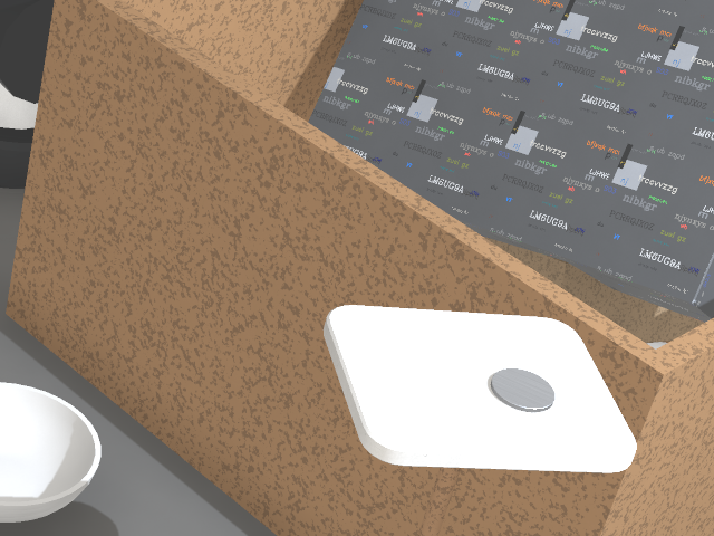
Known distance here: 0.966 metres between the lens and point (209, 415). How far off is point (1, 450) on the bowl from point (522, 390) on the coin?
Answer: 0.373 metres
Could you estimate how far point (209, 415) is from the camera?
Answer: 0.966 metres
